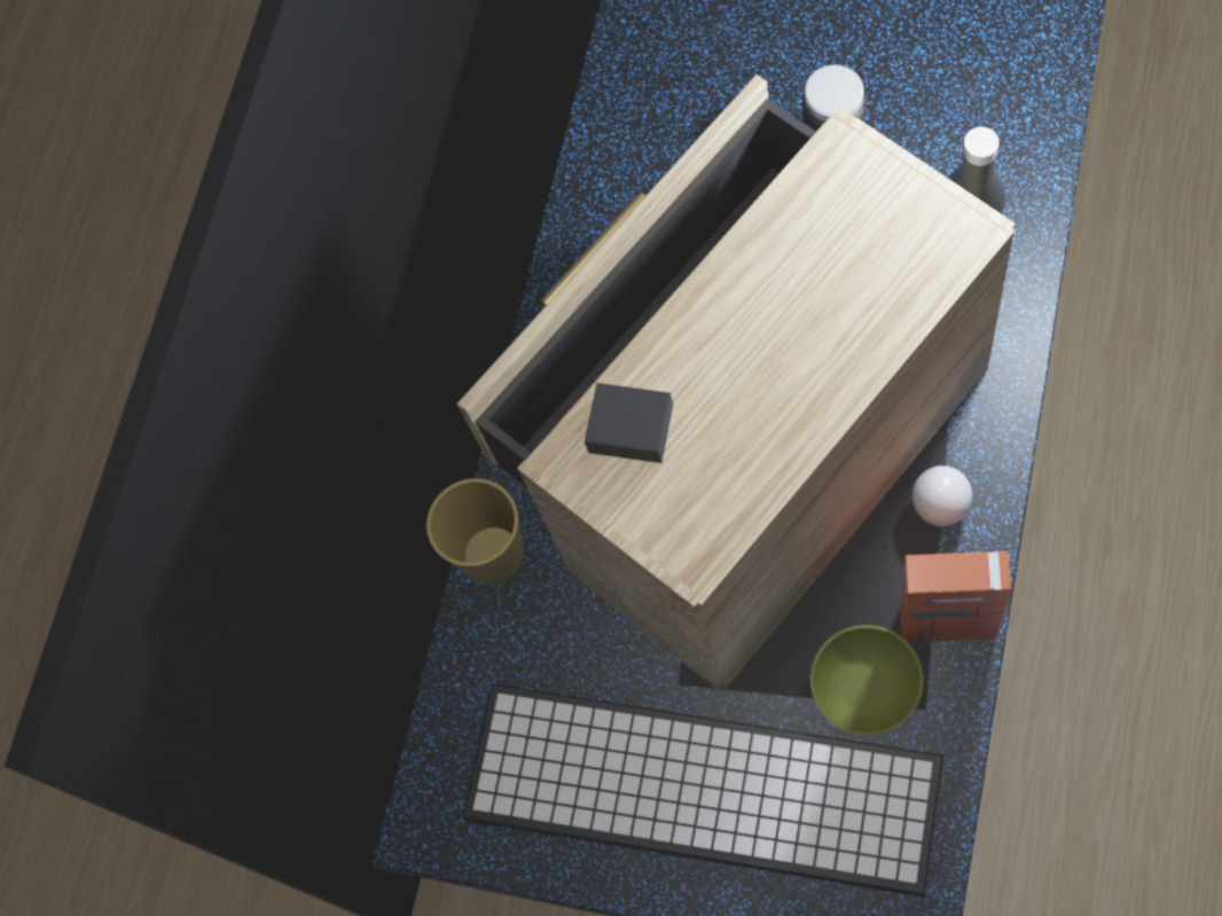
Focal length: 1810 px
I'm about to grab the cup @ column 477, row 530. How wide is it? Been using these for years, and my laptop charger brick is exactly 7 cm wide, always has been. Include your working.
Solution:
Depth ~ 171.6 cm
Edges: (437, 499), (522, 555)
Apparent size = sqrt((522 - 437)**2 + (555 - 499)**2) = 102 px
Real size = depth * apparent size / focal length = 171.6 * 102 / 1810 = 9.7 cm
